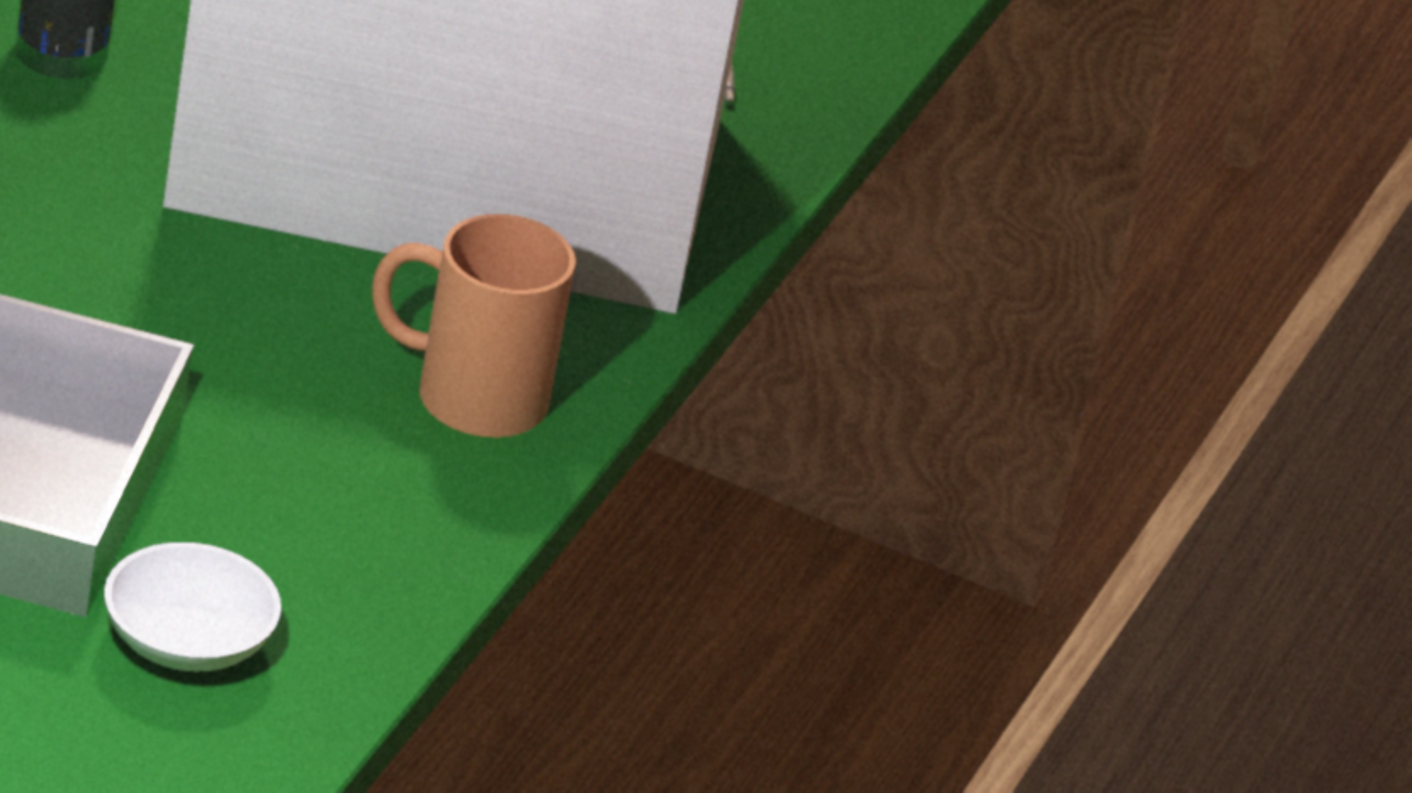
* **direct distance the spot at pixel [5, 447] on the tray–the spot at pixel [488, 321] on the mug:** 0.27 m
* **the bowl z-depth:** 3.37 m
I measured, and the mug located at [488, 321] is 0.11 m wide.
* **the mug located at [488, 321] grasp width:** 0.11 m
